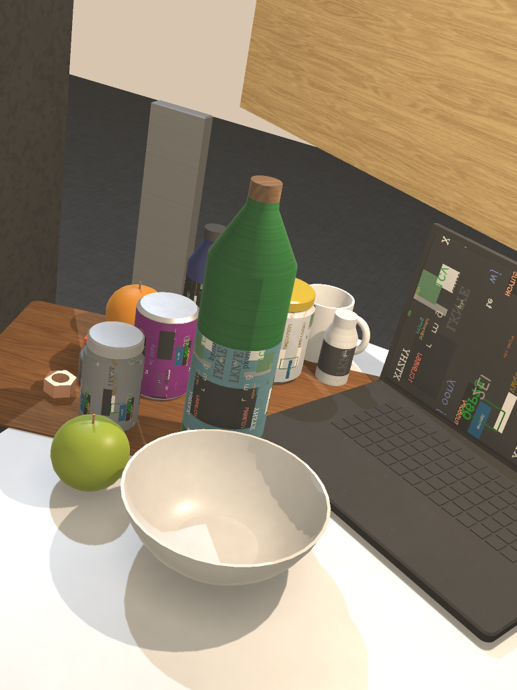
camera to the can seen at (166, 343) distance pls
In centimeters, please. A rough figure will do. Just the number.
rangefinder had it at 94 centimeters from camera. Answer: 94
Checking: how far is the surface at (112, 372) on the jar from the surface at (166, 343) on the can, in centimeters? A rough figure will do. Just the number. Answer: 10
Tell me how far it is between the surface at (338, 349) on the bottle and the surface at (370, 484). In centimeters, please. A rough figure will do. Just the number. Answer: 22
